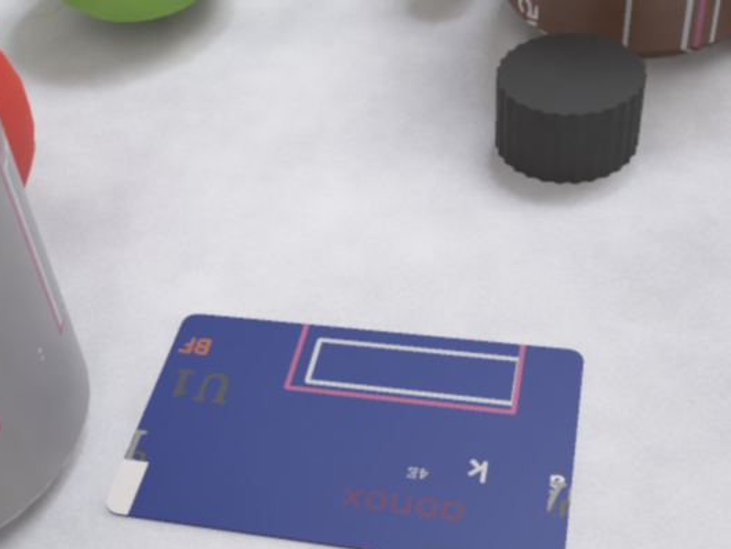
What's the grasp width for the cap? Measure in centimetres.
I'd say 3.3 centimeters.
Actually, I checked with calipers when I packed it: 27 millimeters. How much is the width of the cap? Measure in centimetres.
2.7 centimeters
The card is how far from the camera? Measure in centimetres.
It's 18.2 centimeters away.
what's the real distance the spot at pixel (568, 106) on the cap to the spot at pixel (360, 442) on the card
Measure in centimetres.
Straight line: 7.7 centimeters.
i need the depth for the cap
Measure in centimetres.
21.2 centimeters.
